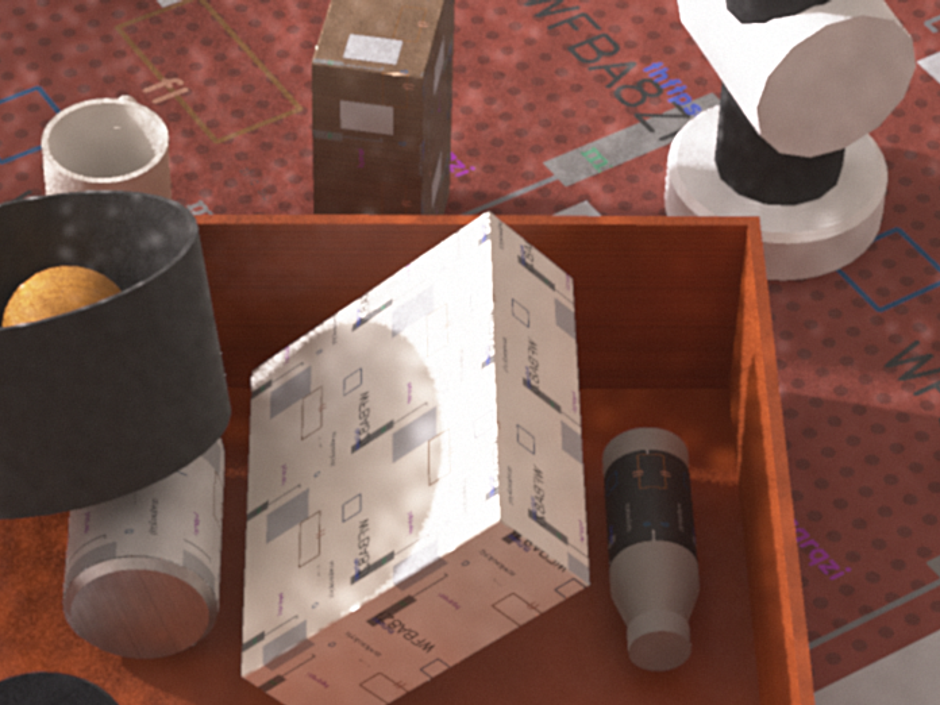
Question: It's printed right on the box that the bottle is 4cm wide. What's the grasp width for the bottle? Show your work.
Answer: Physical size ≈ 4.0 cm (given)
So the width is 4.0 cm.
